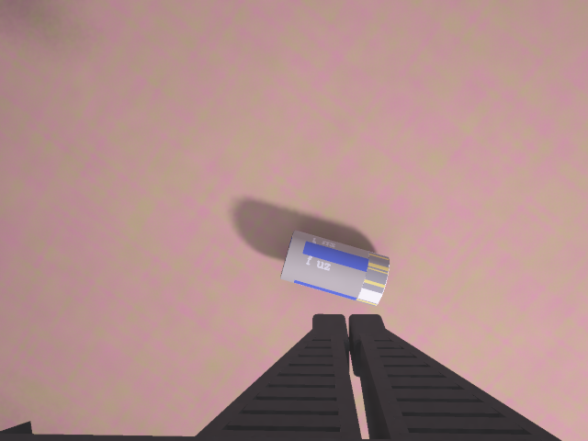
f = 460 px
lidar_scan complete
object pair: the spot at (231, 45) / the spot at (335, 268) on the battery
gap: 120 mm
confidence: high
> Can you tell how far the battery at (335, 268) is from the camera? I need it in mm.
223 mm
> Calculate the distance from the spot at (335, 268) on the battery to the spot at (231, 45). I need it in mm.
120 mm
